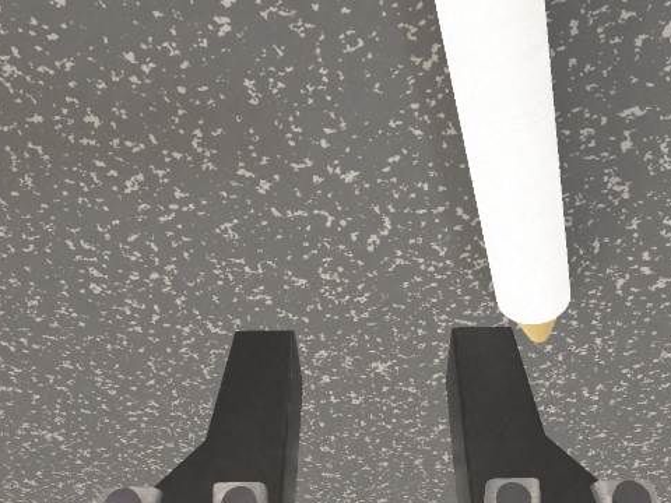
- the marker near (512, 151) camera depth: 0.134 m
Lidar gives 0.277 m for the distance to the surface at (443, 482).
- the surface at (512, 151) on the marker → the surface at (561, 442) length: 0.152 m
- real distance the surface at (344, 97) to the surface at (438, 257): 0.054 m
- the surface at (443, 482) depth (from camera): 0.277 m
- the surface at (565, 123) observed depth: 0.151 m
